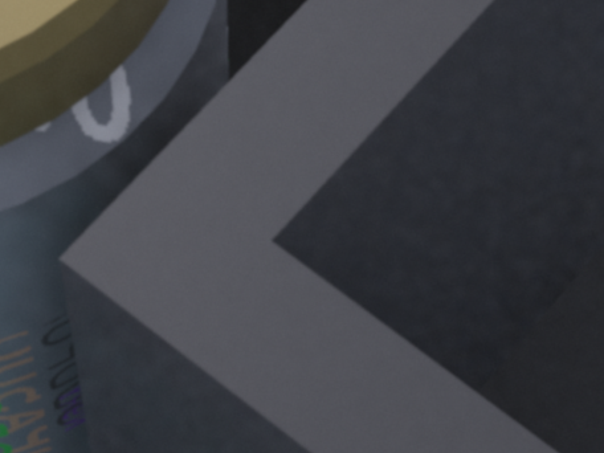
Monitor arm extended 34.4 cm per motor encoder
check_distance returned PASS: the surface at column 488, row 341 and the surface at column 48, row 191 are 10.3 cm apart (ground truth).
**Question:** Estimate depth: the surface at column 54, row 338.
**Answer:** ~25.9 cm

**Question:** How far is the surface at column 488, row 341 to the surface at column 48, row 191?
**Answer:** 10.3 cm

